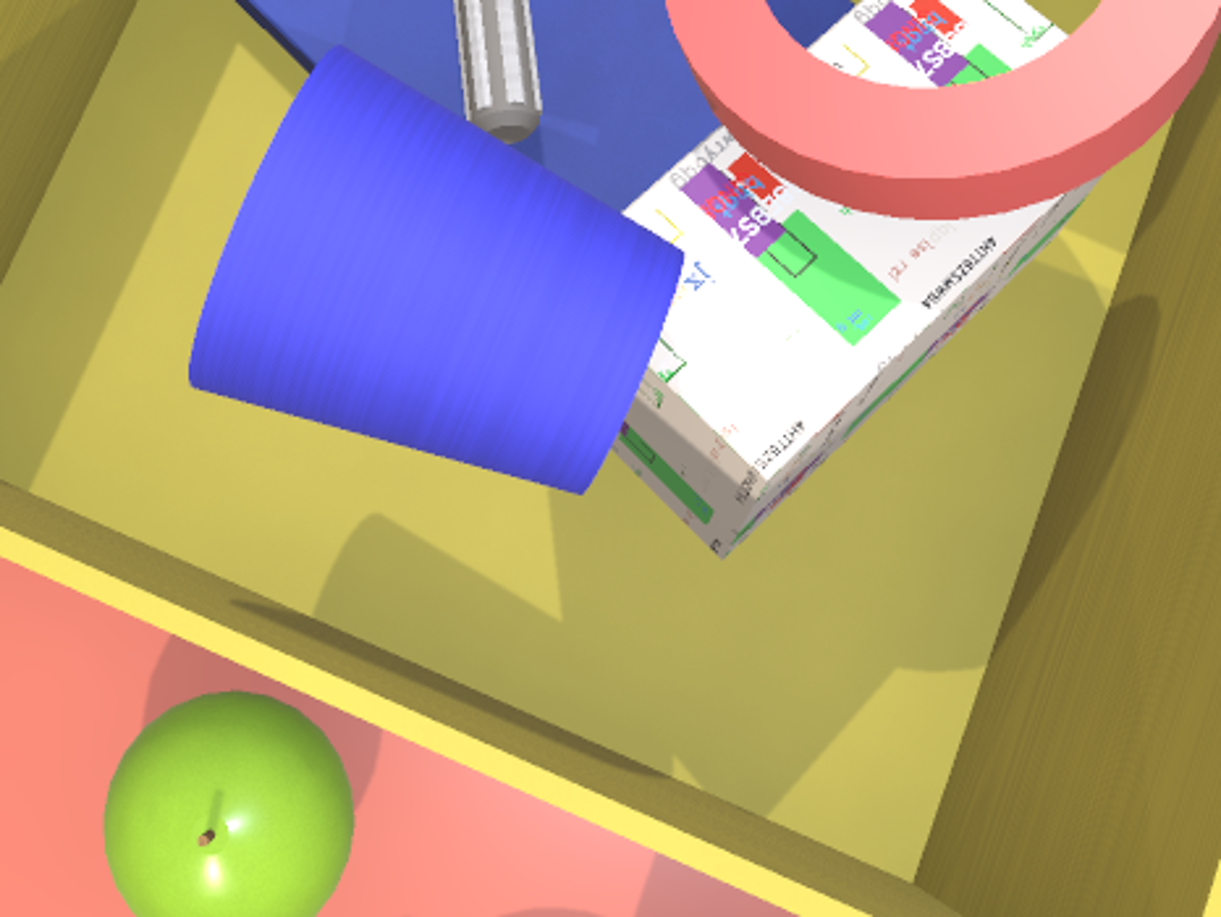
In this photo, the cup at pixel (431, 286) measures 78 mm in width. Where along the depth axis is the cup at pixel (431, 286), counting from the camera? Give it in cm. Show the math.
Actual size = 7.8 cm (as stated)
Endpoints: (241, 205), (641, 376)
Size in the image = √((641 − 241)² + (376 − 205)²) = 435 px
Focal length ≈ 1670 px
Distance from the camera = focal length × actual size ÷ size in the image = 1670 × 7.8 ÷ 435 = 29.9 cm
